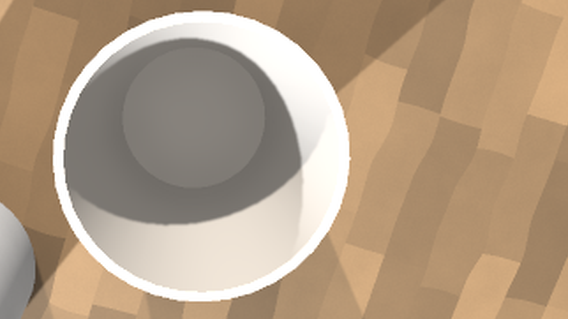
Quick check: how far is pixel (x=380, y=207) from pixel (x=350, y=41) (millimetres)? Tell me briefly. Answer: About 68 mm, straight-line.
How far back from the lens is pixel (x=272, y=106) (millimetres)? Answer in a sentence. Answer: I'd estimate 308 mm.
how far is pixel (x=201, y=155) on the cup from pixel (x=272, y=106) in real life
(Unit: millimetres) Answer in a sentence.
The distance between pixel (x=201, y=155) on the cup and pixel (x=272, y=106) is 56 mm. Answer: I get 56 mm.
